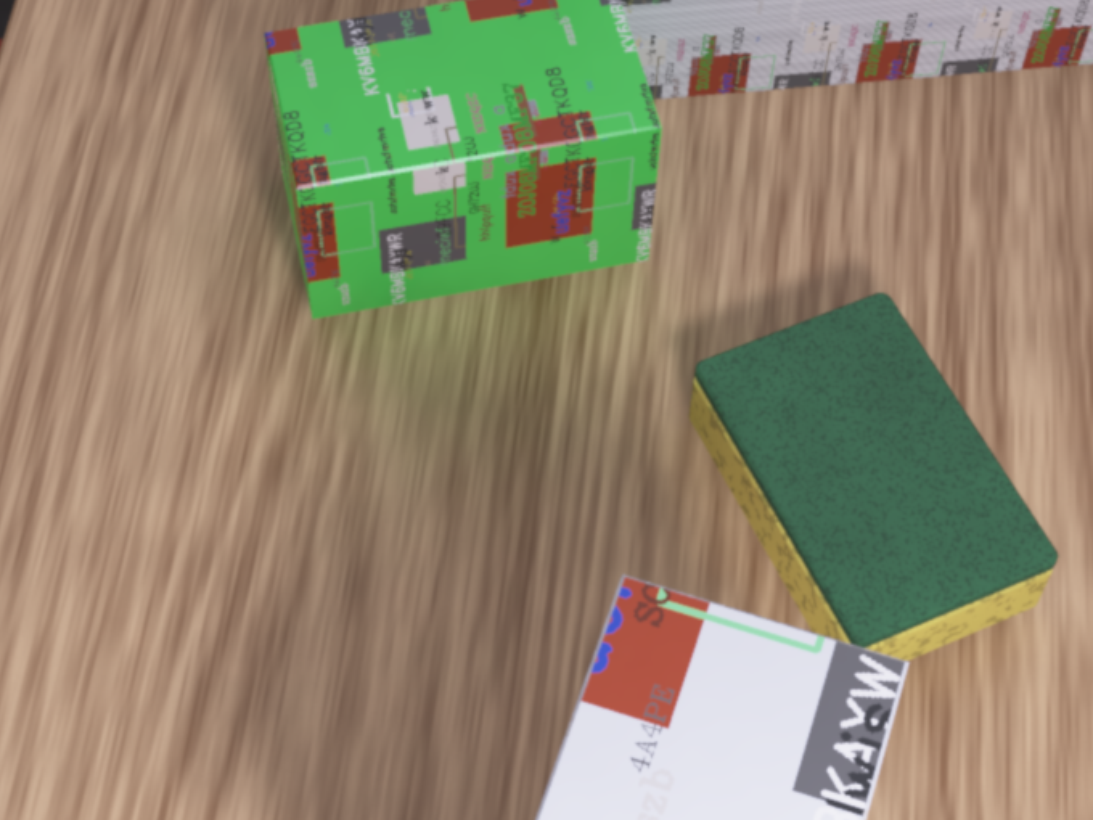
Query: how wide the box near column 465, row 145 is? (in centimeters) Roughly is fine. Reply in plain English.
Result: I'd estimate 12 centimetres.
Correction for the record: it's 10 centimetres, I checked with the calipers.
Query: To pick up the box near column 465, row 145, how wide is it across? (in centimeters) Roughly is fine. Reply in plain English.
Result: It's 10 centimetres, as stated.
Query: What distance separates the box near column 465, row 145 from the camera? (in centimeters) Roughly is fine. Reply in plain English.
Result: That's 59 centimetres.
